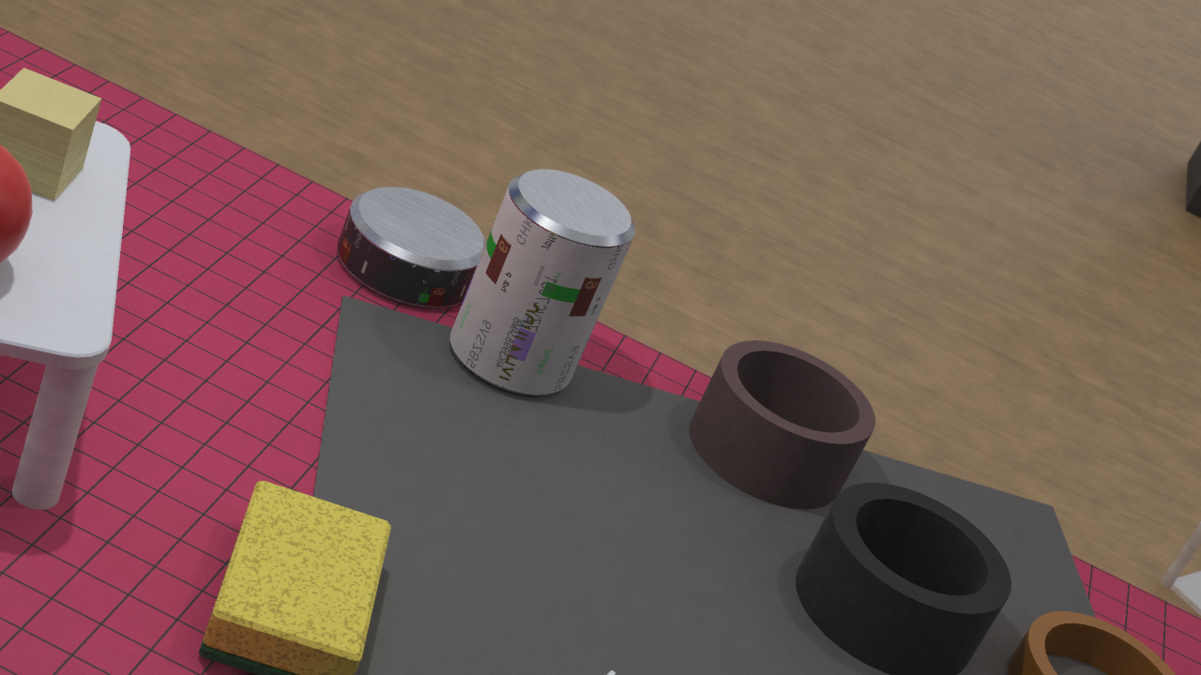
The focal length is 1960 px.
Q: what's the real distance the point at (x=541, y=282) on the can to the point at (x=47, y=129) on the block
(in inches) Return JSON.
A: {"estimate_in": 11}
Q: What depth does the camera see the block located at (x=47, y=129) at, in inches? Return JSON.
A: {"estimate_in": 35.5}
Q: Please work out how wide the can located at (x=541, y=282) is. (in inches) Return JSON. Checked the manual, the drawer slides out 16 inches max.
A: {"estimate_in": 2.9}
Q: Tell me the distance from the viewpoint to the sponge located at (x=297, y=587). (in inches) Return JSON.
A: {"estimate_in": 33.7}
